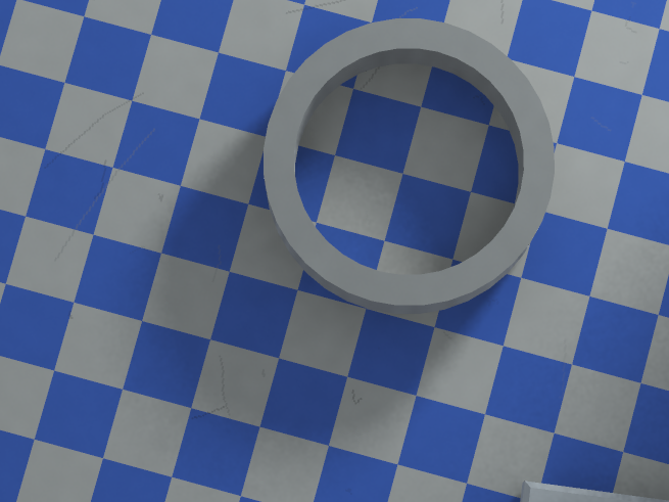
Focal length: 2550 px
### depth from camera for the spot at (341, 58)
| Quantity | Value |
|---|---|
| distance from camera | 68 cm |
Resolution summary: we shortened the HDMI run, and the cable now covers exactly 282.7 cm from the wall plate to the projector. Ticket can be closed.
68 cm

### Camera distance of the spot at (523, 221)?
67.4 cm

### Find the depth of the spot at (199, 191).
69.4 cm

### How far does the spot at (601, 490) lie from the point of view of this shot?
68.3 cm

